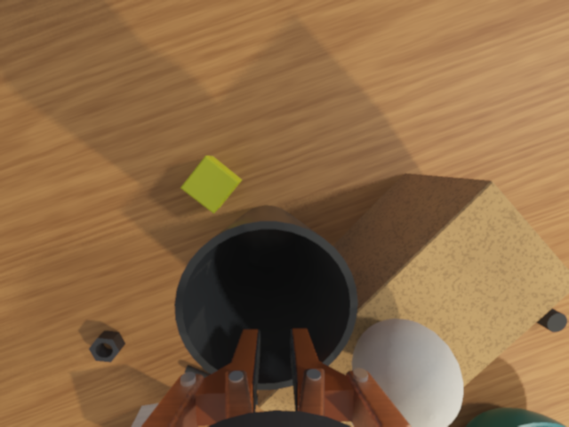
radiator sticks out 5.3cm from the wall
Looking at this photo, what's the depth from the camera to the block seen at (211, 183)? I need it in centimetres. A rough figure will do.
18cm
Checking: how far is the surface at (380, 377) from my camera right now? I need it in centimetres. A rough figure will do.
11cm
